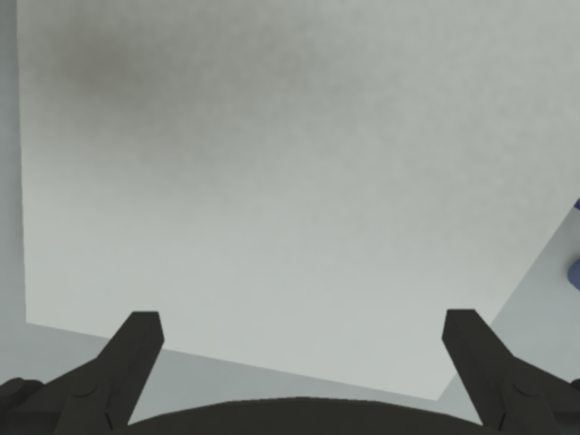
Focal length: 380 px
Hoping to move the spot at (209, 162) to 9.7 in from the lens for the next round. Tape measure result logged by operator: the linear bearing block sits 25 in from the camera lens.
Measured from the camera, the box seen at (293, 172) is 6.9 in away.
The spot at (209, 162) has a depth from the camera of 6.8 in.
